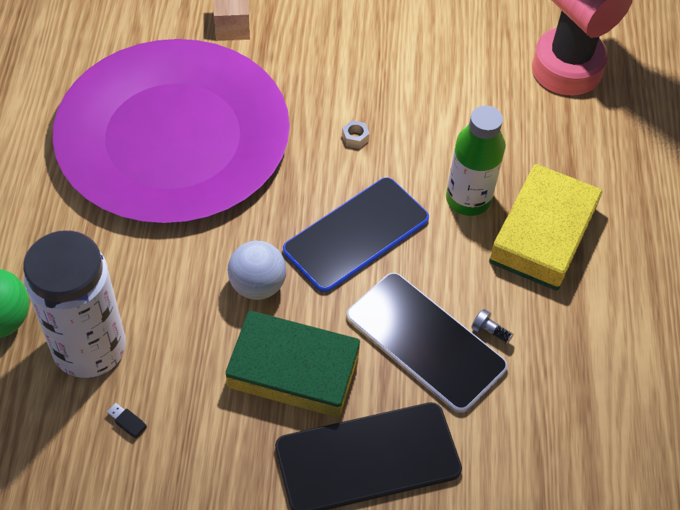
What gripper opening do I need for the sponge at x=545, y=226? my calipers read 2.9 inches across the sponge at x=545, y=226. 2.9 inches
